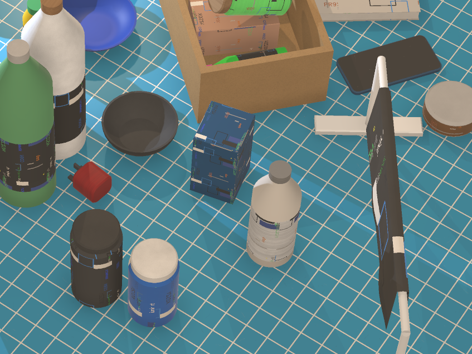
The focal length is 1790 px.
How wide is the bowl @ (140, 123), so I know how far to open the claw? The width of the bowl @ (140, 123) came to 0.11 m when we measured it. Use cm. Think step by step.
Actual size: about 11.0 cm, as given
So the width is 11.0 cm.
